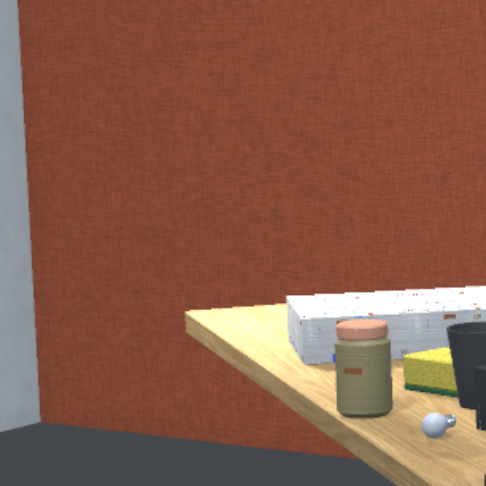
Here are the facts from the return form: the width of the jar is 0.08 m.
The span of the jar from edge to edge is 0.08 m.
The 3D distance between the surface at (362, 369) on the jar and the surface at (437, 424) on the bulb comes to 0.21 m.
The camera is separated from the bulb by 4.4 m.
